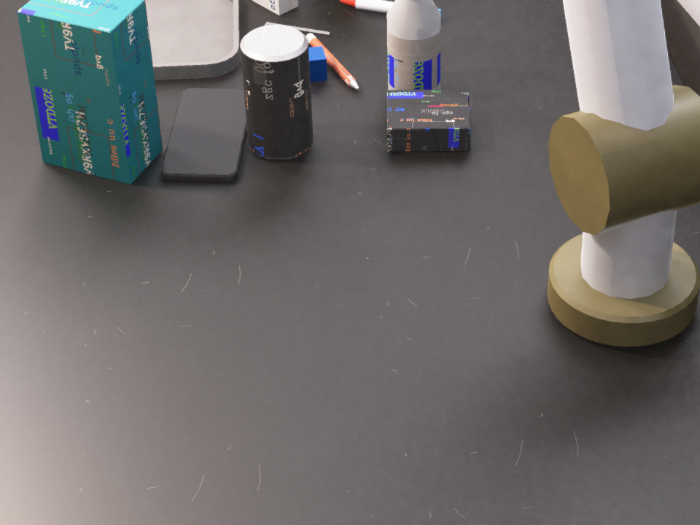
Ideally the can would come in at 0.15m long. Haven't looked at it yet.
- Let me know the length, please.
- 0.13m.
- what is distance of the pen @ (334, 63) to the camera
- 1.82m.
